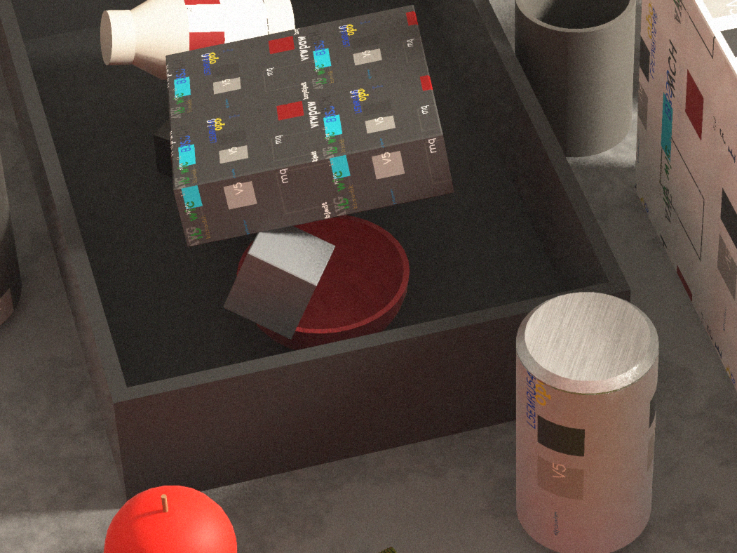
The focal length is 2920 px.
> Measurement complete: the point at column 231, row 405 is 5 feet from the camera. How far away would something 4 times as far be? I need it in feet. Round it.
That would be 20 feet.
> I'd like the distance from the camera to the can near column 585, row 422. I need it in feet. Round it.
The depth is 5 feet.
